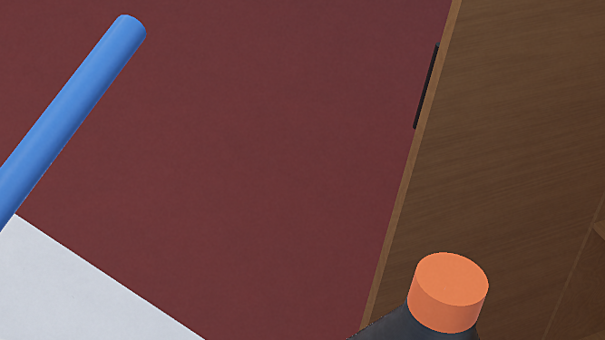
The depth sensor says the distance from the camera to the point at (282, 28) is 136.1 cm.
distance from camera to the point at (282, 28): 136.1 cm
